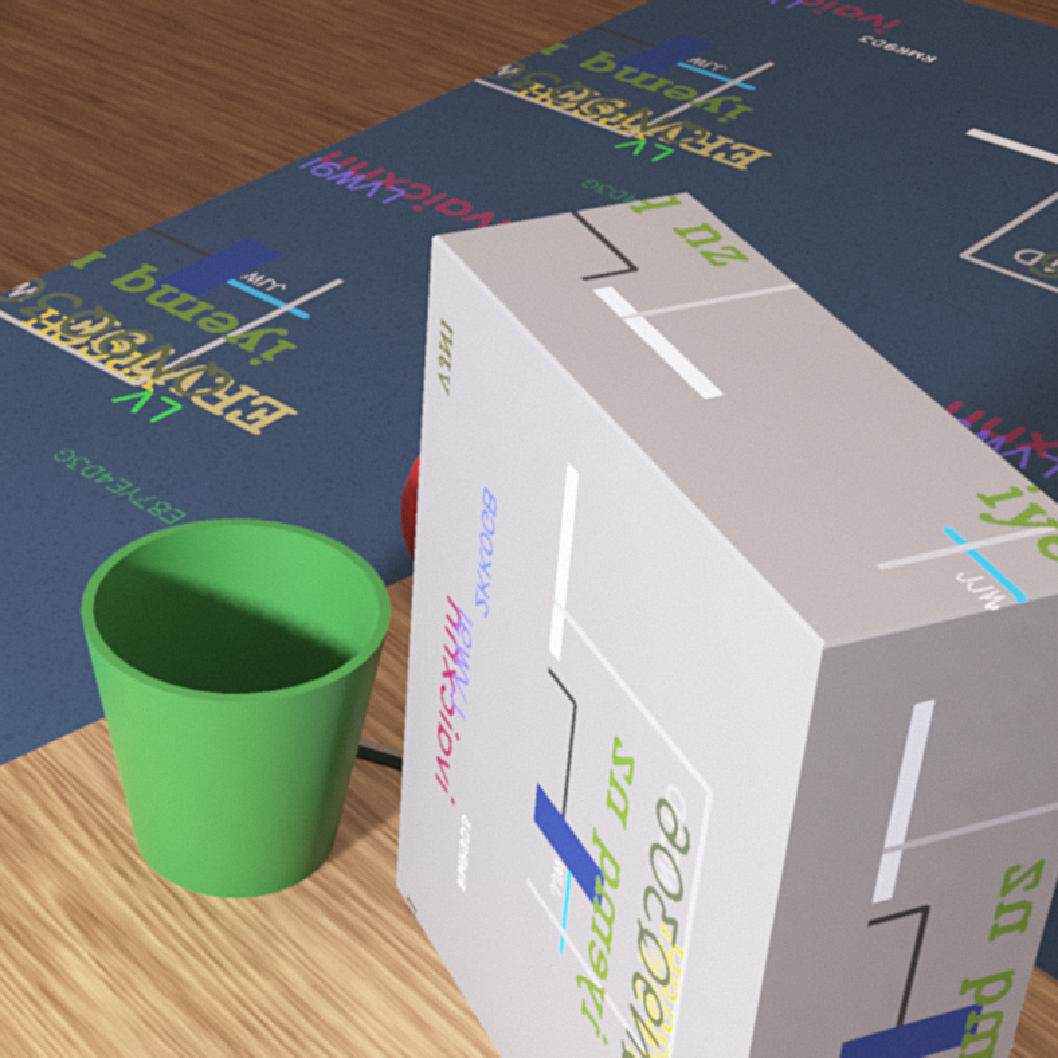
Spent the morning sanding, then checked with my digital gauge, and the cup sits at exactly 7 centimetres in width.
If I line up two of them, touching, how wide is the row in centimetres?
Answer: Going by the figure you gave, it's 14 cm.
